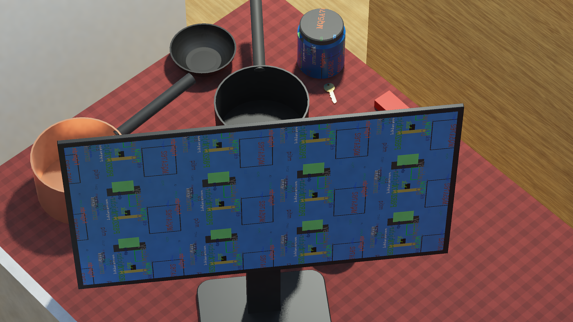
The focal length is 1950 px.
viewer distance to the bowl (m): 3.7
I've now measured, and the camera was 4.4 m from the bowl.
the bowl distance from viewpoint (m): 4.4
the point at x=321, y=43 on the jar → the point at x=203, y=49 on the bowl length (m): 0.3
